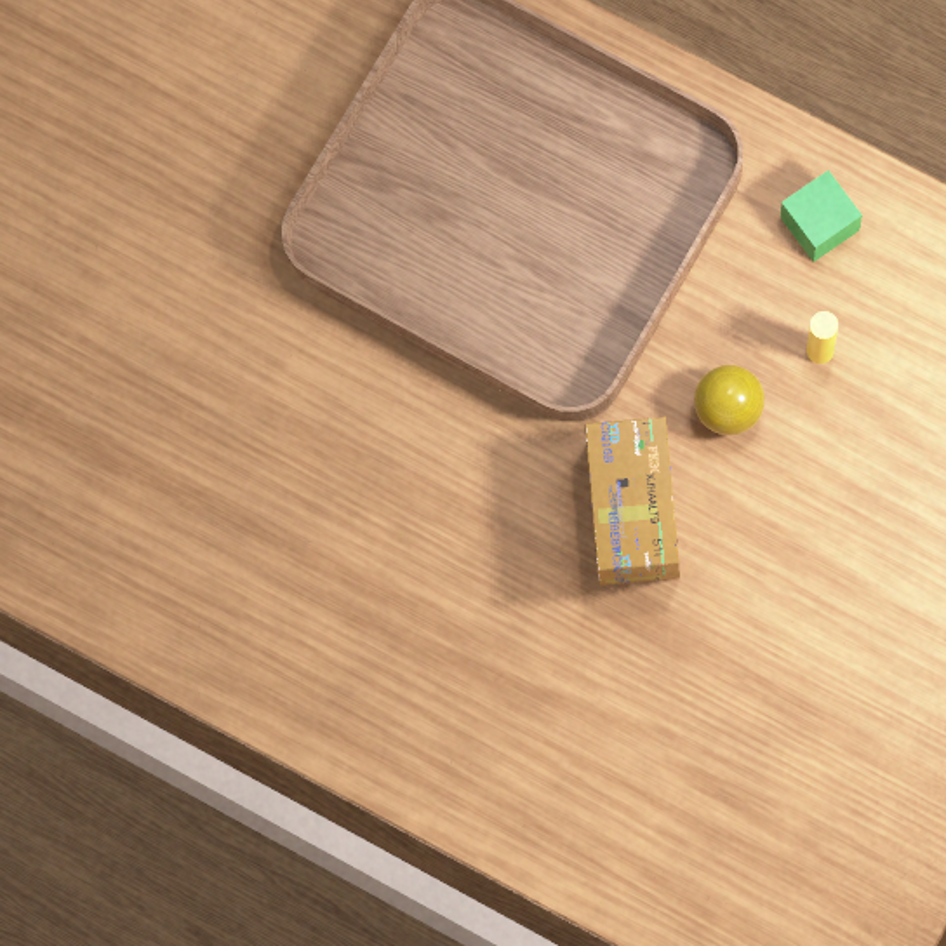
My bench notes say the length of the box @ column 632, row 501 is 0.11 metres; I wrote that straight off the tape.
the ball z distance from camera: 2.27 metres
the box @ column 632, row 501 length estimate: 0.11 metres
